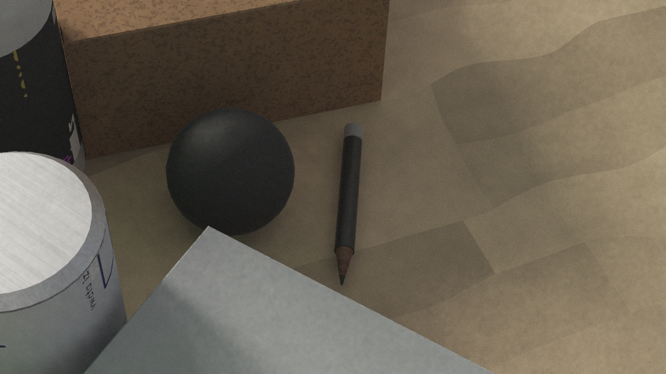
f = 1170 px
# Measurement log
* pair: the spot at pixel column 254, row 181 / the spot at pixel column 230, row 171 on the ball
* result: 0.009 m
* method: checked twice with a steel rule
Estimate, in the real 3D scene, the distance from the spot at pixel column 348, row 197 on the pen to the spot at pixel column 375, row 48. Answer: I get 0.061 m.
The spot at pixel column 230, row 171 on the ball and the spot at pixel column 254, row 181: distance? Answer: That's given as 0.009 m.
